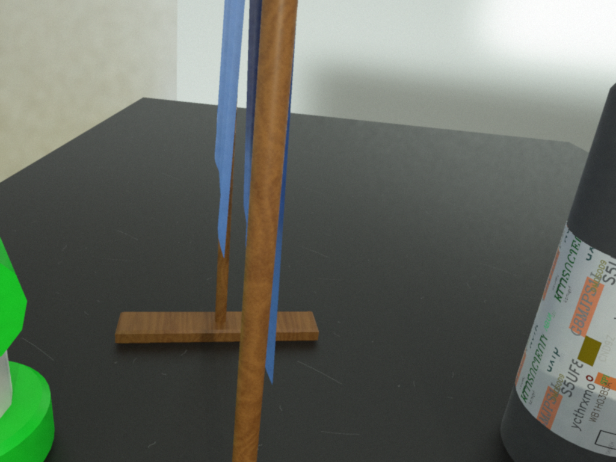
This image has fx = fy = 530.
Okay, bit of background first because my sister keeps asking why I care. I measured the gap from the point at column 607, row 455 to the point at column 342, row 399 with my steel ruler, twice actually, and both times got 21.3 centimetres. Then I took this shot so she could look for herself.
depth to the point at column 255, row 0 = 35.3 centimetres
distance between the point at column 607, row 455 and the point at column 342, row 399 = 21.3 centimetres
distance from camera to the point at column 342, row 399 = 49 centimetres
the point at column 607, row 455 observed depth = 38.8 centimetres
